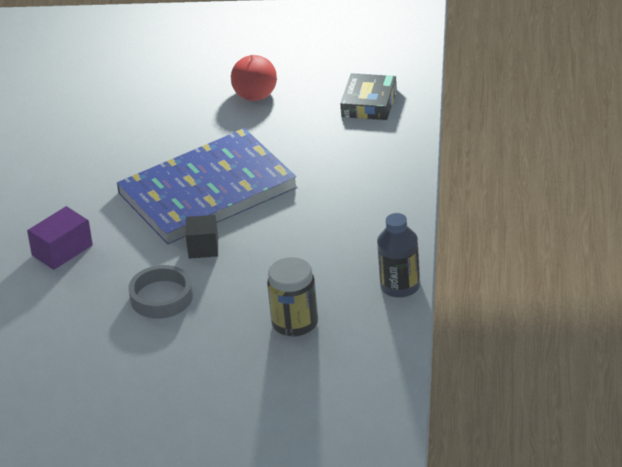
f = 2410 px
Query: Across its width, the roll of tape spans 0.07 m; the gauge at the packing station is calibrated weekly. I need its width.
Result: 0.07 m
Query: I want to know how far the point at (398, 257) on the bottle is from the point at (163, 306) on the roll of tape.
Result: 0.27 m
